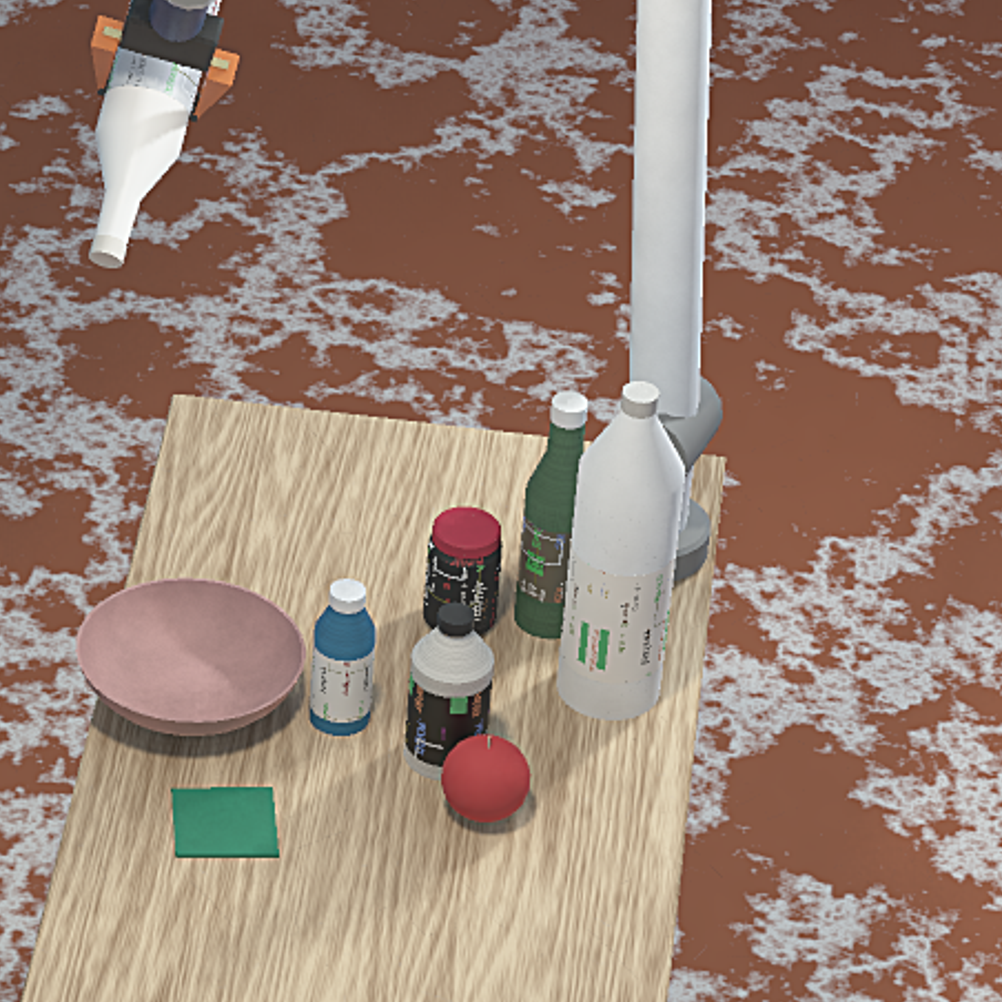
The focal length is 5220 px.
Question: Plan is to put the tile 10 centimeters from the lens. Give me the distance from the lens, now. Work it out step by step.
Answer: True size ≈ 8.4 cm
Edges: (174, 822), (275, 822)
Apparent size = 275 − 174 = 101 px
Distance from the camera = focal length × true size / apparent size = 5220 × 8.4 / 101 = 434.1 cm
